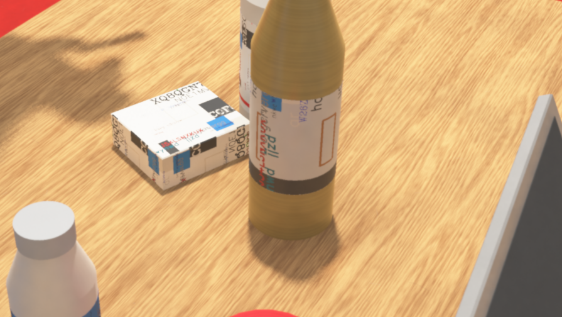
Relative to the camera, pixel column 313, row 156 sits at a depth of 65 cm.
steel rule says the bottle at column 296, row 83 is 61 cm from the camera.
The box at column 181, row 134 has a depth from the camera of 73 cm.
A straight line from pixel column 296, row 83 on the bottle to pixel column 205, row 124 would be 15 cm long.
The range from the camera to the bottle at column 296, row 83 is 61 cm.
